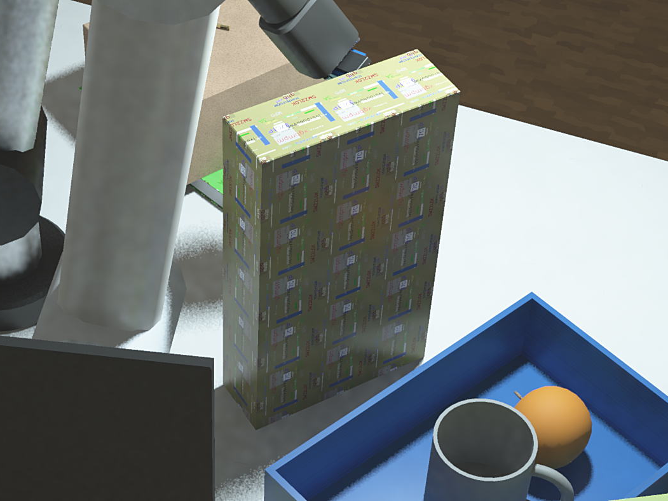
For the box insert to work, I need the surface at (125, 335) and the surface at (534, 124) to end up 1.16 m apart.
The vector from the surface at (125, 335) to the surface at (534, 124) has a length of 1.605 m.
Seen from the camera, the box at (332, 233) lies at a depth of 1.217 m.
